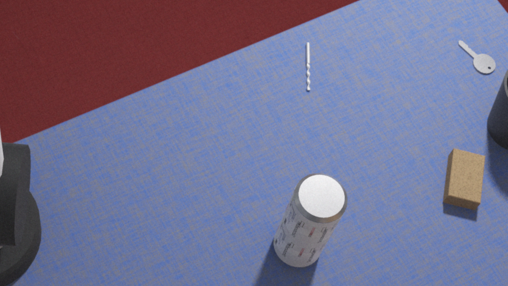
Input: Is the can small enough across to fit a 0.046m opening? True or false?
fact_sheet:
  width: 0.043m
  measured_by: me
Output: true
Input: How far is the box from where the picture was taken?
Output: The camera is 0.914m from the box.
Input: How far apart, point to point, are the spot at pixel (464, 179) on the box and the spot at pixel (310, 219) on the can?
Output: It comes to 0.211m.
